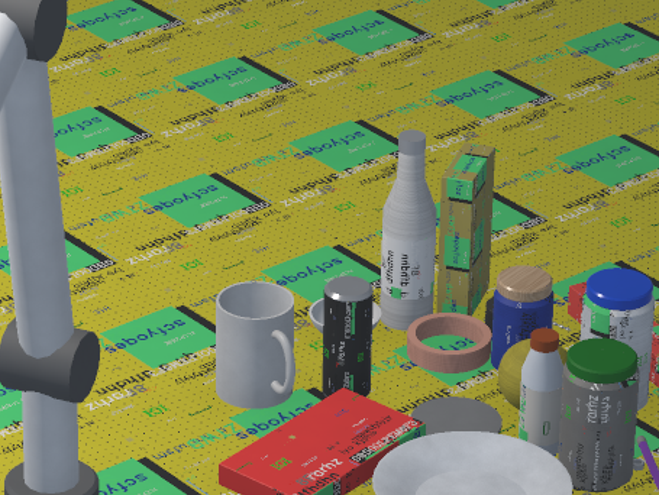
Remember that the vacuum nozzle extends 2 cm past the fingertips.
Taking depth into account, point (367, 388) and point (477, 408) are 12 cm apart.
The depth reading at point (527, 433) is 389 cm.
